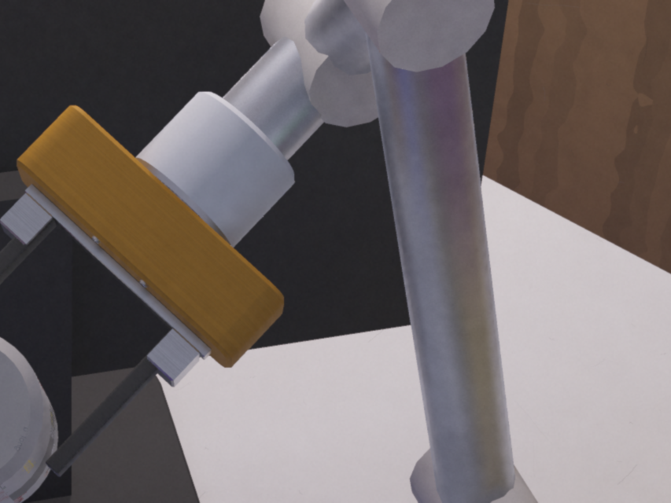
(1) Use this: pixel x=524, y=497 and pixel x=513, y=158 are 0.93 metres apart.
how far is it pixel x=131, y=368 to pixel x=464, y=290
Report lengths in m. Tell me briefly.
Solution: Straight line: 0.48 metres.
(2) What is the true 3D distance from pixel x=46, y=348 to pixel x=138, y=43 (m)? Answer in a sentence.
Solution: It comes to 0.24 metres.
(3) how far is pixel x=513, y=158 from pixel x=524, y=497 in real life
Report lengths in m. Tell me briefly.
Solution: Straight line: 0.93 metres.
